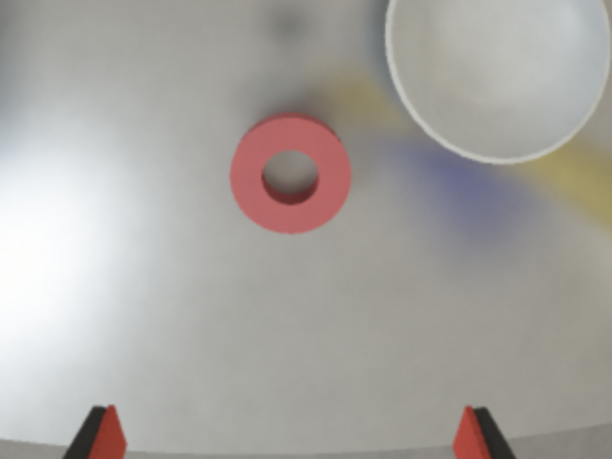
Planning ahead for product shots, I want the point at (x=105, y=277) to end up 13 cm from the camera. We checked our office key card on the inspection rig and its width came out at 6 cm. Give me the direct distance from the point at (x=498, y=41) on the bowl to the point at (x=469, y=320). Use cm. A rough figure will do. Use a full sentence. The segment joining the point at (x=498, y=41) on the bowl and the point at (x=469, y=320) has a length of 19 cm.
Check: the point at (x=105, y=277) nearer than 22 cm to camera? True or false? False
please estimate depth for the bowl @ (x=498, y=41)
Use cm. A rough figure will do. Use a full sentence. The camera depth at the bowl @ (x=498, y=41) is 26 cm.
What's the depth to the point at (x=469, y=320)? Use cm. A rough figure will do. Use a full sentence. The distance from the camera to the point at (x=469, y=320) is 34 cm.
